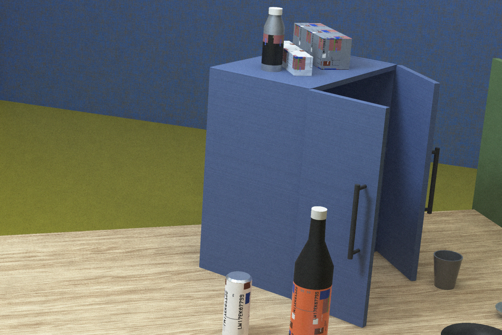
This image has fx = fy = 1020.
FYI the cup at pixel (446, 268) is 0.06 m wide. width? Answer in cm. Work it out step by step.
Actual span = 6.0 cm (your figure)
There's nothing to calculate: the width is 6.0 cm.
